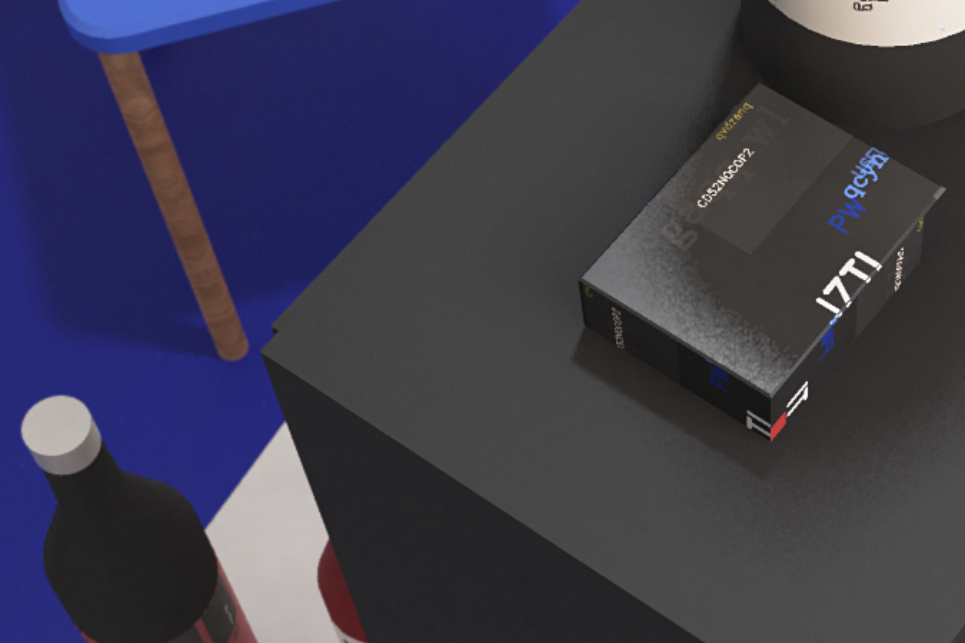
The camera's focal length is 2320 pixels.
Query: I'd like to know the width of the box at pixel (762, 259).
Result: 9.1 centimetres wide.
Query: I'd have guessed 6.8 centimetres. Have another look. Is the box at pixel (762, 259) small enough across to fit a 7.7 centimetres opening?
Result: no
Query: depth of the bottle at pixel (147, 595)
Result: About 108.7 centimetres.
